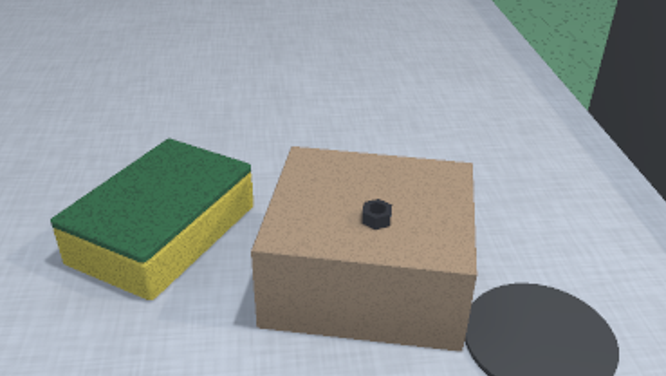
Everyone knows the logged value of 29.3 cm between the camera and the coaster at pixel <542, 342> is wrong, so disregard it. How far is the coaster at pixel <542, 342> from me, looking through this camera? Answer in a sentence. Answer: The distance between the lens and the coaster at pixel <542, 342> is 37 cm.
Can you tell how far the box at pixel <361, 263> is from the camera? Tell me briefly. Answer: The depth at the box at pixel <361, 263> is 34.2 cm.
